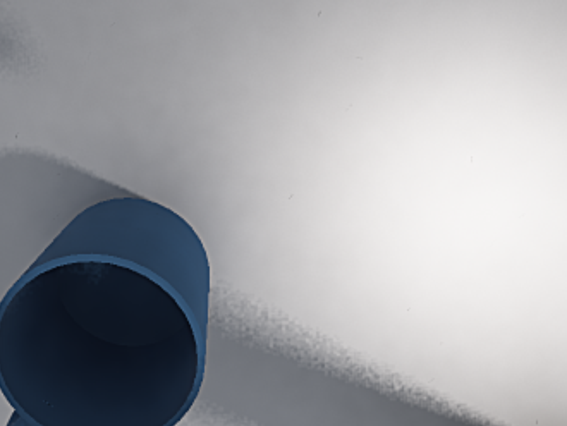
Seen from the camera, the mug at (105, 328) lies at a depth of 329 millimeters.
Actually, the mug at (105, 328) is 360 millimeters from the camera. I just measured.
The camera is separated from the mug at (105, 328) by 360 millimeters.
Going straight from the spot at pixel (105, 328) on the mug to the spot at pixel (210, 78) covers 157 millimeters.
